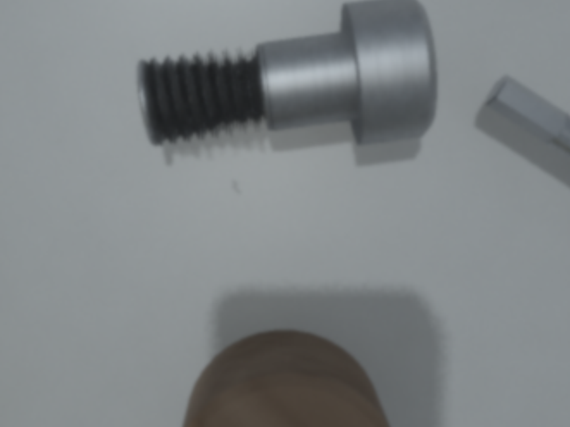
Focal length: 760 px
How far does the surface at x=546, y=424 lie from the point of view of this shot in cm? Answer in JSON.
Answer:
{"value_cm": 12.1}
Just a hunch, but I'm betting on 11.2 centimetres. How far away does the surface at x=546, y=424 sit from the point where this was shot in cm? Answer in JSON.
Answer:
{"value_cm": 12.1}
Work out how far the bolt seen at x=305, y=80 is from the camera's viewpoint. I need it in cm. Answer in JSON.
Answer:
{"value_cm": 9.7}
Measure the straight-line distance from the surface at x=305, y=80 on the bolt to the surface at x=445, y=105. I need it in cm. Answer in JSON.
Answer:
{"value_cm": 2.6}
